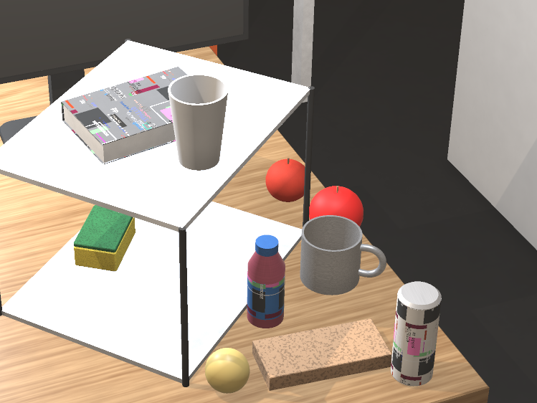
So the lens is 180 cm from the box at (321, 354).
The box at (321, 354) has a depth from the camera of 180 cm.
